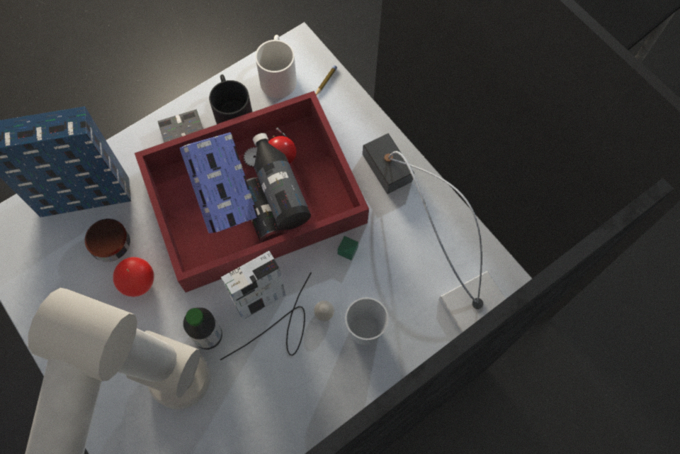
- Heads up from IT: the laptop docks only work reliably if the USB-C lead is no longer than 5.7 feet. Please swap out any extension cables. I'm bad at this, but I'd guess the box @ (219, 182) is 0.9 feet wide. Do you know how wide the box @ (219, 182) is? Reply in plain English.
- roughly 0.3 feet
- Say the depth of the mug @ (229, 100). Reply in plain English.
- 5.2 feet.
